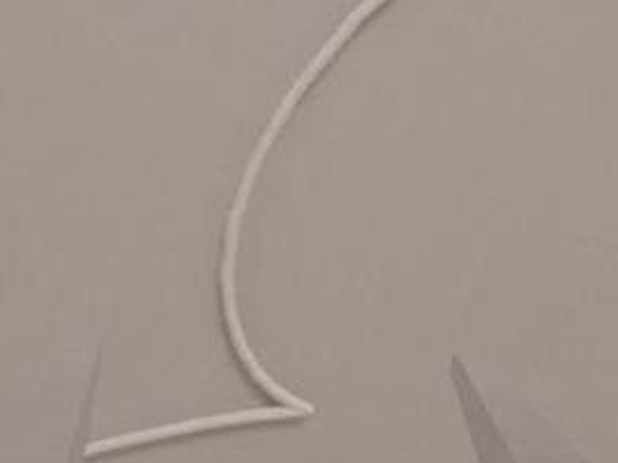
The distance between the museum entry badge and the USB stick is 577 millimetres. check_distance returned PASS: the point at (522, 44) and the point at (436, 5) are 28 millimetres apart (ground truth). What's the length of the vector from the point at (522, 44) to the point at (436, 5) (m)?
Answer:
0.028 metres
